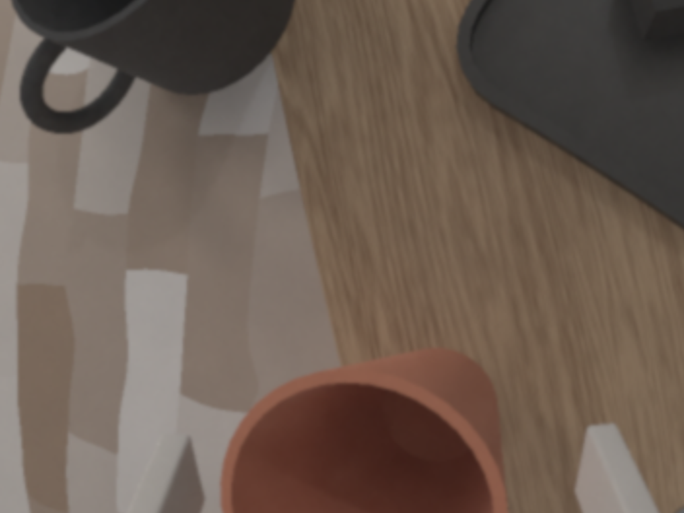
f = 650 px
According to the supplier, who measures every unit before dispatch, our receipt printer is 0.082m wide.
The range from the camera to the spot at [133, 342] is 0.29m.
